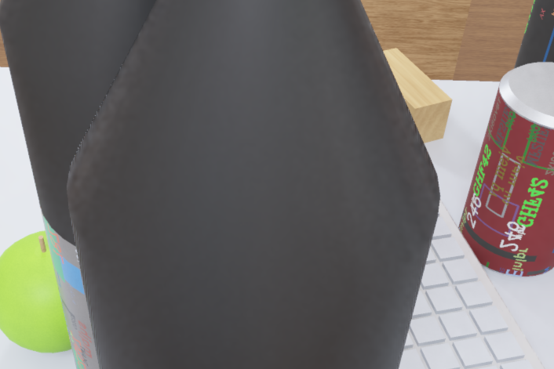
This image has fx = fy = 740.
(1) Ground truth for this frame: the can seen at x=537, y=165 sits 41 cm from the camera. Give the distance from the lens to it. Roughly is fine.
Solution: 41 cm.
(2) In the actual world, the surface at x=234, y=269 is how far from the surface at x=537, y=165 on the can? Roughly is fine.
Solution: Around 31 cm.
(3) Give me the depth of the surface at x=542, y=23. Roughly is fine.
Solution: Around 51 cm.
